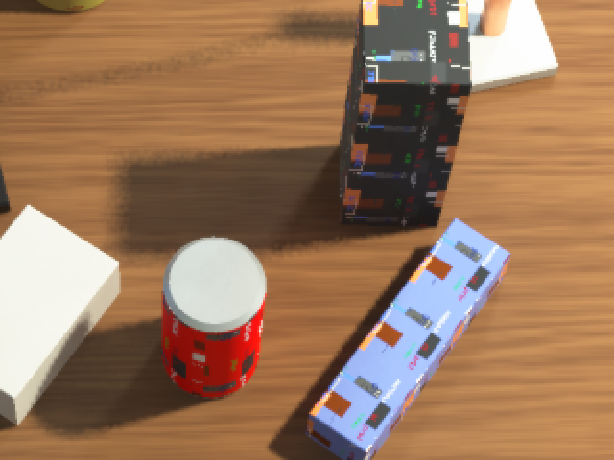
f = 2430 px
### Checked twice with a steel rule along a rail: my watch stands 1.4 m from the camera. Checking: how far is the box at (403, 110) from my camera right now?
Roughly 1.56 m.

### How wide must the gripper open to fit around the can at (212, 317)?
It measures about 0.06 m.

